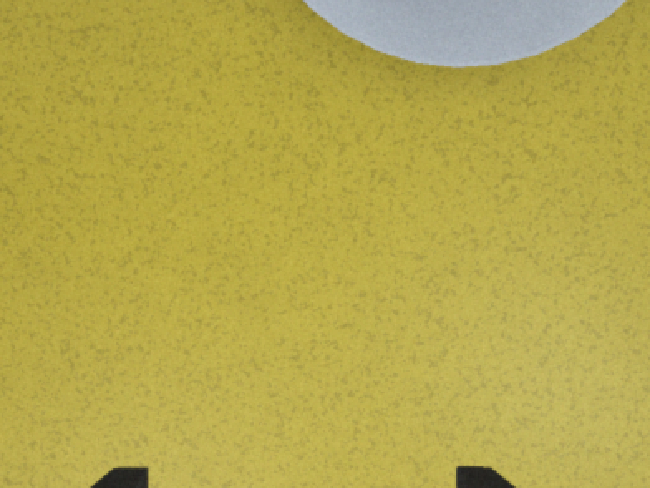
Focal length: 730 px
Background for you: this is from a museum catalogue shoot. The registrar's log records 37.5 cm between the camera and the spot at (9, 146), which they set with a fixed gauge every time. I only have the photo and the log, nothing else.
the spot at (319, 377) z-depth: 40 cm.
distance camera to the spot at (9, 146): 37.5 cm.
